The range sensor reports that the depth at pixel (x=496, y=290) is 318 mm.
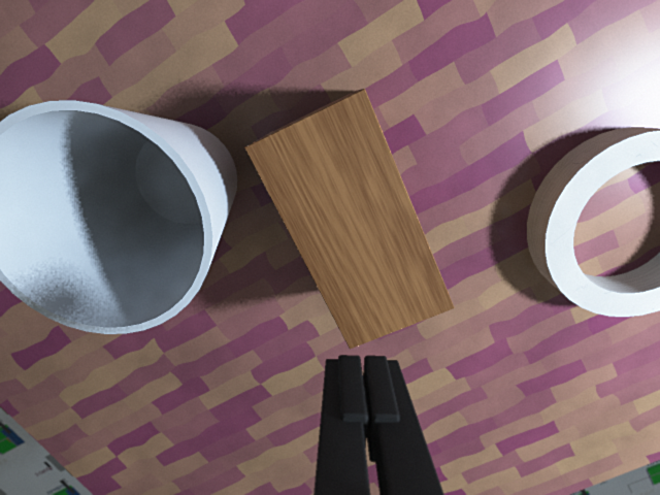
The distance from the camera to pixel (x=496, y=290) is 318 mm.
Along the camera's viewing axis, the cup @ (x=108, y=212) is 256 mm out.
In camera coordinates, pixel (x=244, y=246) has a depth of 308 mm.
